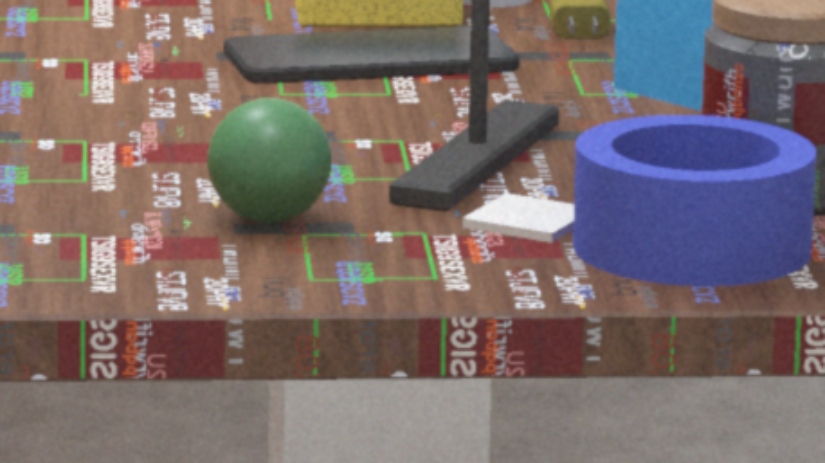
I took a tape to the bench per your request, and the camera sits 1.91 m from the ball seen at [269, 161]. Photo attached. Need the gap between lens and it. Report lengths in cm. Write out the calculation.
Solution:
Depth = 191.0 cm (as stated)
There's nothing to calculate: the depth is 191.0 cm.
